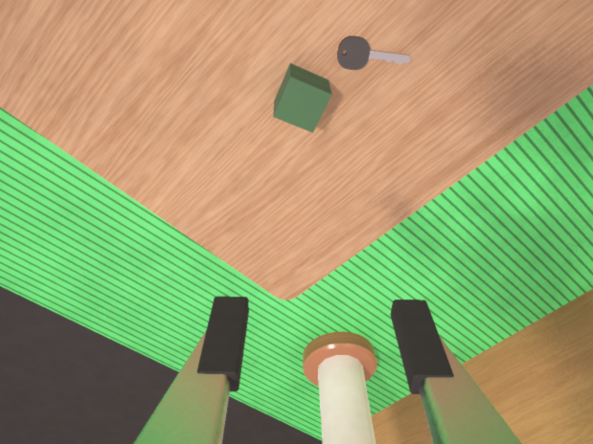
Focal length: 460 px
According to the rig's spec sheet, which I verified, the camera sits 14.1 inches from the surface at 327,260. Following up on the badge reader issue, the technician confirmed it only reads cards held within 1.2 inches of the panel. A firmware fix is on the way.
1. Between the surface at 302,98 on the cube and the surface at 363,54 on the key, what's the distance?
1.8 inches
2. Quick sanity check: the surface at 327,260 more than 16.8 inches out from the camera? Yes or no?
no
